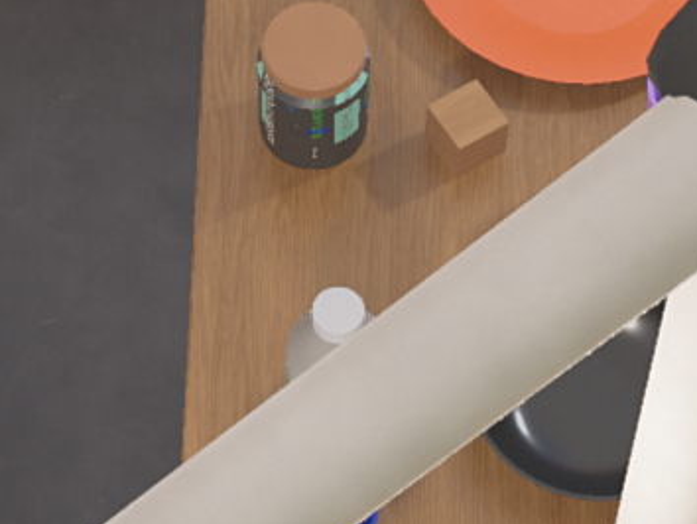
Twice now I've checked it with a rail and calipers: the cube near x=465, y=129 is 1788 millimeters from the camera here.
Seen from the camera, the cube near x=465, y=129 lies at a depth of 1788 millimeters.
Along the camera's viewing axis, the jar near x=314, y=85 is 1718 millimeters out.
